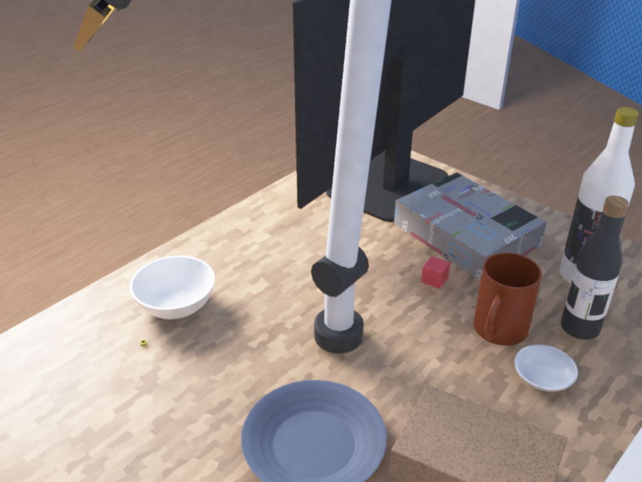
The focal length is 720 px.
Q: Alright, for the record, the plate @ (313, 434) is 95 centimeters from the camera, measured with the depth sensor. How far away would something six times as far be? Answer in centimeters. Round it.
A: 570 centimeters
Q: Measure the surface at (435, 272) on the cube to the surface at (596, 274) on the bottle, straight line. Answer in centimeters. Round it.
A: 25 centimeters
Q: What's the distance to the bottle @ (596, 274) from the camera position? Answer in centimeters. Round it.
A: 103 centimeters
